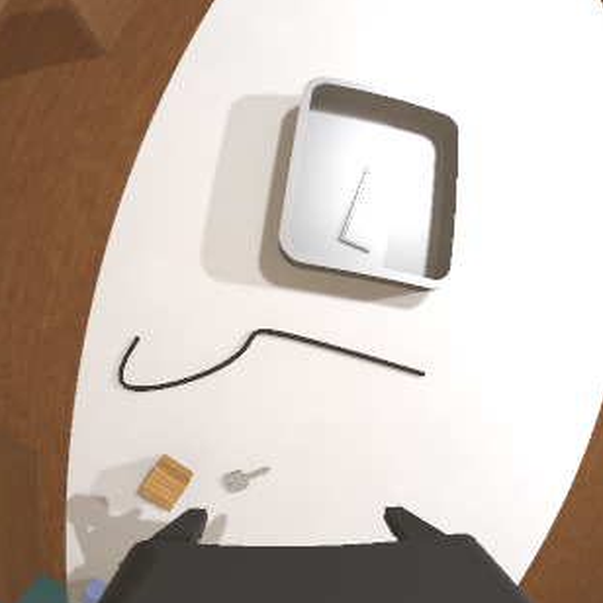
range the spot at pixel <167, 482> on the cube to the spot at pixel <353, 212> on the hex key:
11 inches
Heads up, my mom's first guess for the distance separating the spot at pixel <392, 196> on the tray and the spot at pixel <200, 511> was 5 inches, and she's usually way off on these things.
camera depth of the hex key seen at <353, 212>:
13 inches
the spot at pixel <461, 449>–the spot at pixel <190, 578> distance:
13 inches
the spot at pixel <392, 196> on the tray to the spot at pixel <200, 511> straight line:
12 inches
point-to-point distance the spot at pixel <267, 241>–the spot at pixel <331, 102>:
6 inches
